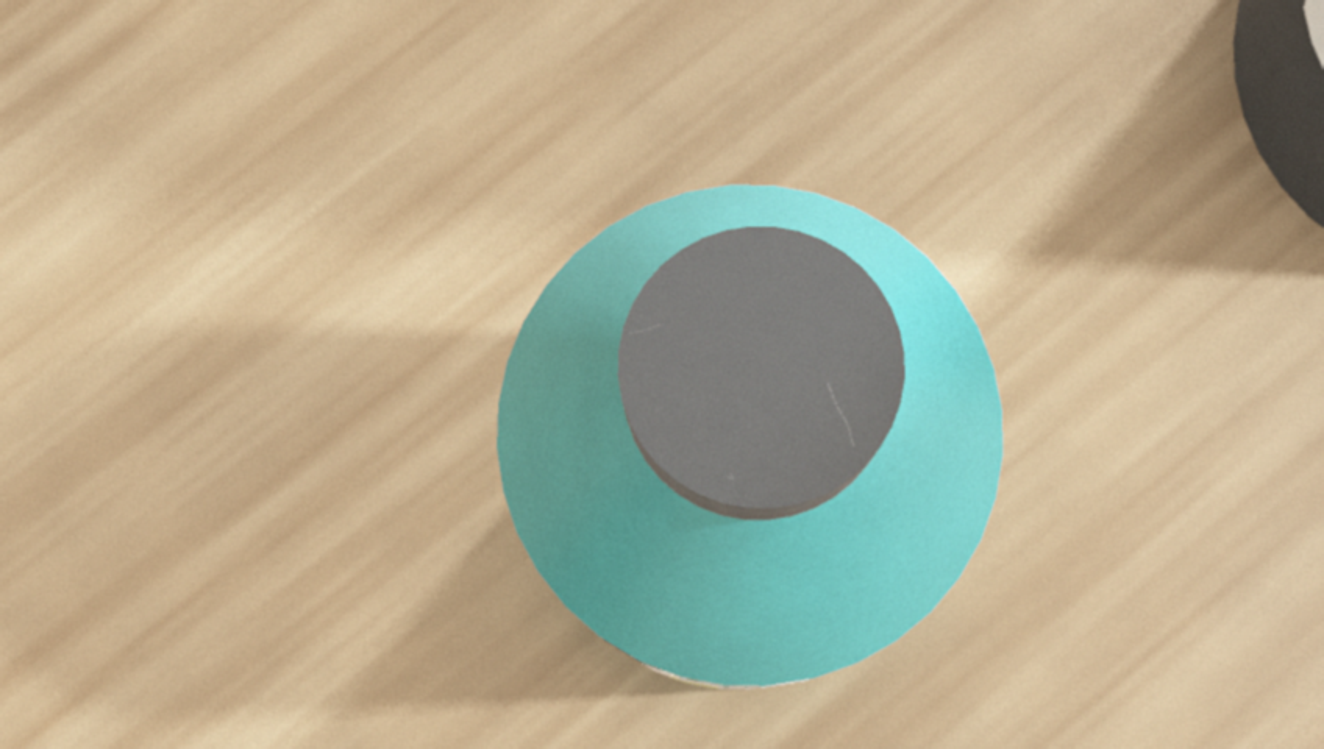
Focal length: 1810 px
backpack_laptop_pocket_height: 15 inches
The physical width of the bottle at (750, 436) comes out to 2.5 inches.
